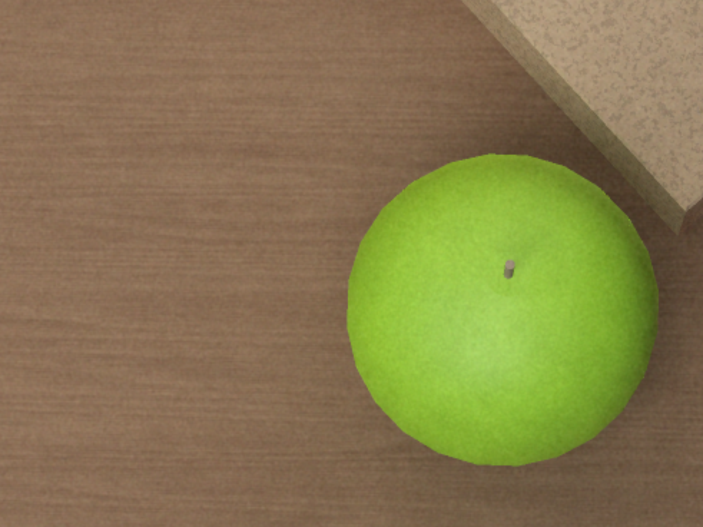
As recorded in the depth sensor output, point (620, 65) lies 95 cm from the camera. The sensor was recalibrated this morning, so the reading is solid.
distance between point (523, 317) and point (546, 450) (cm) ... 4
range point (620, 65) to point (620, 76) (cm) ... 0.3
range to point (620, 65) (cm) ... 95
